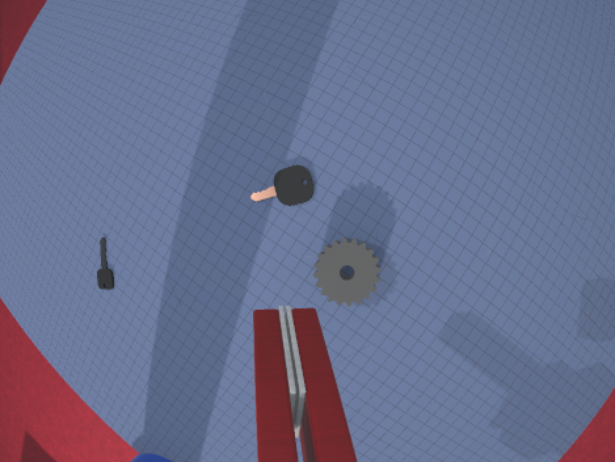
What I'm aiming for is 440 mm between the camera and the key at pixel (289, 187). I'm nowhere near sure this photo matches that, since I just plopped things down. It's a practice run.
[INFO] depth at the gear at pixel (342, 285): 213 mm
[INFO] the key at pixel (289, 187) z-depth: 236 mm
